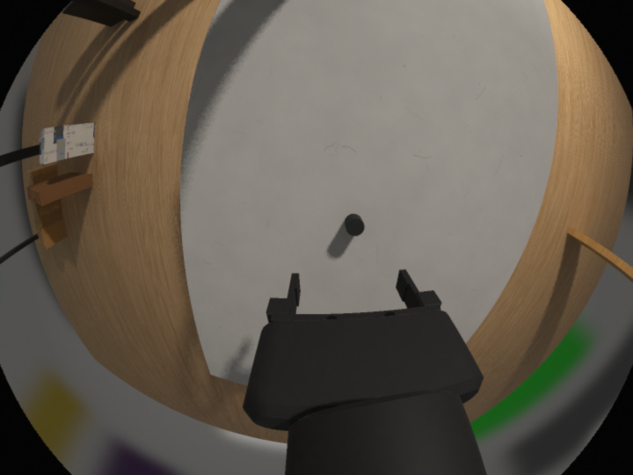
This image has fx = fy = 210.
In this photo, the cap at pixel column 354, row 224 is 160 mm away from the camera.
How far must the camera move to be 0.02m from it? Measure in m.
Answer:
That comes to 0.14m.
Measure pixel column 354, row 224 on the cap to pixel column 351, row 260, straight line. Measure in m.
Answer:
It comes to 0.041m.
